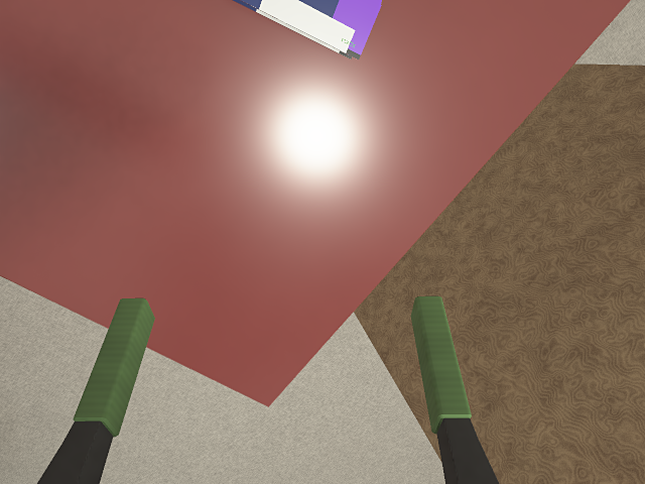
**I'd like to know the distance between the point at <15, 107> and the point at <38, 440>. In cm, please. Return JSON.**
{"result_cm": 149}

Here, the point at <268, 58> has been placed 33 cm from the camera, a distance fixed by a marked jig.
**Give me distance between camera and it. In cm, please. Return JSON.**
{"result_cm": 33}

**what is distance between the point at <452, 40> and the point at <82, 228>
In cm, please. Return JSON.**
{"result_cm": 33}

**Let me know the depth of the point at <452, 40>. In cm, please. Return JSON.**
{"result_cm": 36}

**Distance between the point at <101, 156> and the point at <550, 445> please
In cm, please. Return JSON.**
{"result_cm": 63}

